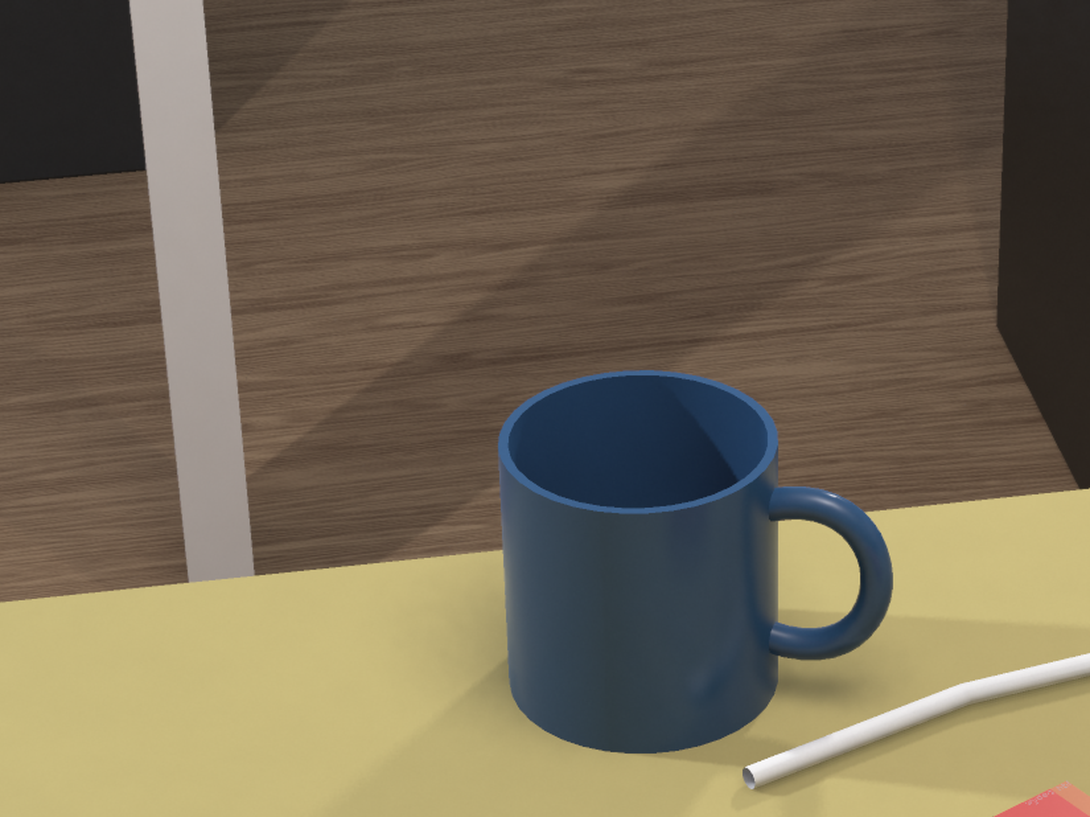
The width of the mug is 11.5 cm.
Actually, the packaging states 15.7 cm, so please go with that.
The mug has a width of 15.7 cm.
